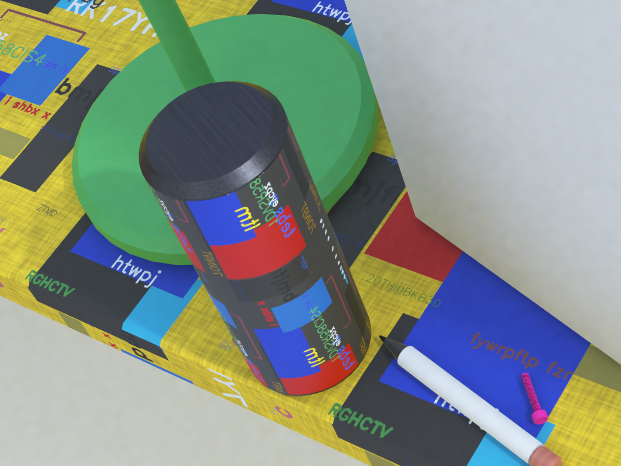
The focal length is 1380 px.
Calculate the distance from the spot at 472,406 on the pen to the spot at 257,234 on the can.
11.3 cm

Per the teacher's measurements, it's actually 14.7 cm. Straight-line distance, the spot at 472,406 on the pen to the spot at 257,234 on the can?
14.7 cm, as you mentioned.

